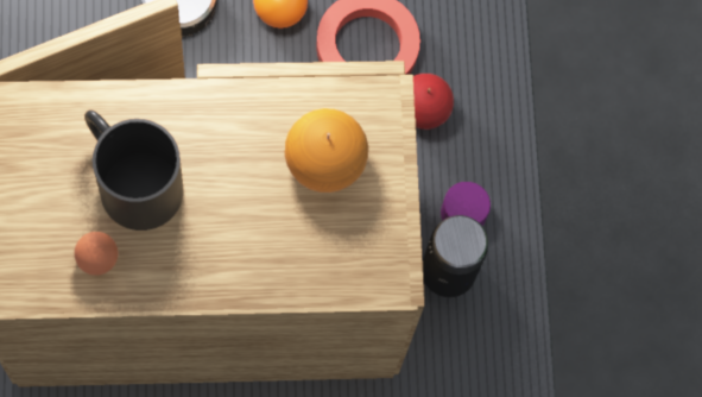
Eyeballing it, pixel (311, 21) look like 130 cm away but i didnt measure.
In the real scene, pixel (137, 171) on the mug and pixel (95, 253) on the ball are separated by 10 cm, point to point.
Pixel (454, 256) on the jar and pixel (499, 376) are 17 cm apart.
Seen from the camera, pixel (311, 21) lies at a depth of 211 cm.
